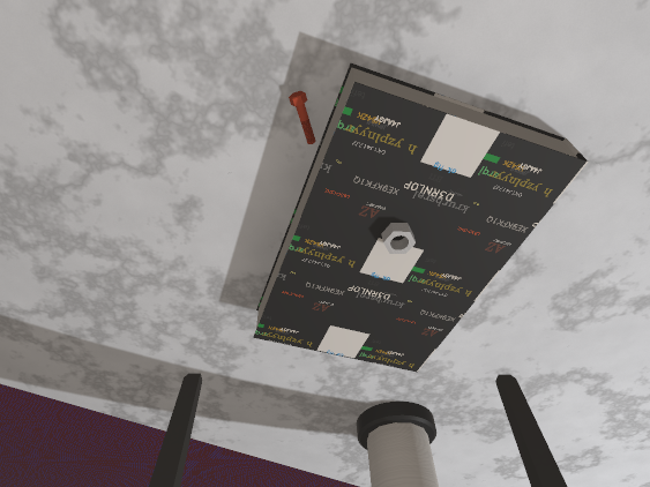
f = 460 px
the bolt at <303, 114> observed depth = 0.29 metres
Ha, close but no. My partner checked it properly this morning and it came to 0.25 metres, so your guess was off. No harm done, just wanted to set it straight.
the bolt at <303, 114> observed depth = 0.25 metres
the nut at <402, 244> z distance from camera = 0.28 metres
